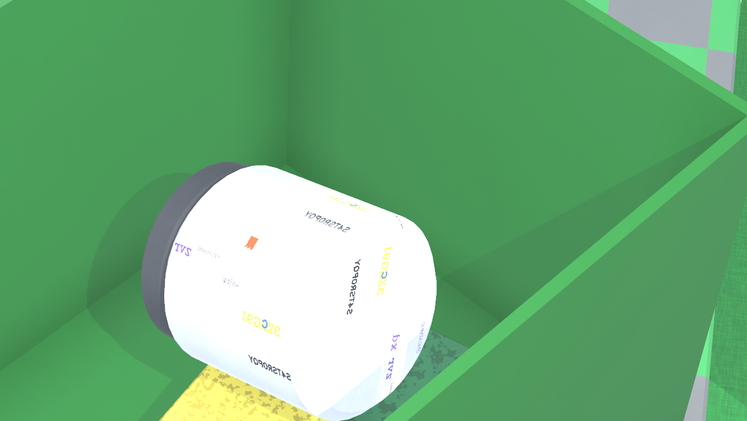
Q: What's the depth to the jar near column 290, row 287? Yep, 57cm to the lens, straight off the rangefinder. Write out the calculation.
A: Depth ≈ 57.0 cm (given)
Answer: 57.0 cm
